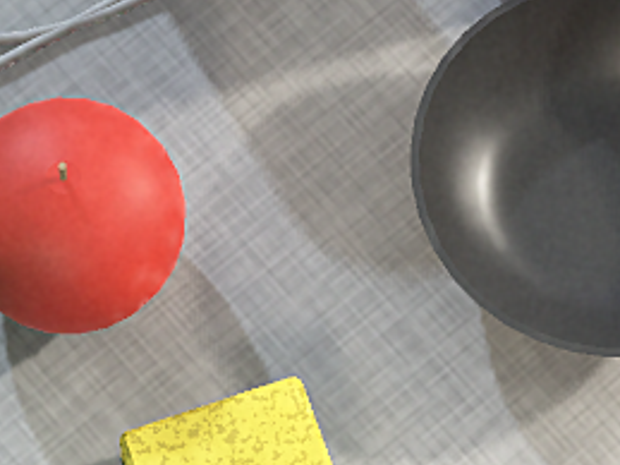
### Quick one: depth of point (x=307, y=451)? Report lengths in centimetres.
117.4 cm

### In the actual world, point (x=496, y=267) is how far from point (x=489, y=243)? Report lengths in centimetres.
1 cm

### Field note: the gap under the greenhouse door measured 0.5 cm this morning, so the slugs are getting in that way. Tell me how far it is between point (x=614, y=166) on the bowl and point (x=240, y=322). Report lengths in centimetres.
14 cm

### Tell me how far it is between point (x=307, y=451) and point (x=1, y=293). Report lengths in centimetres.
11.3 cm

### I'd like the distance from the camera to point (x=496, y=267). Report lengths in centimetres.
121.3 cm

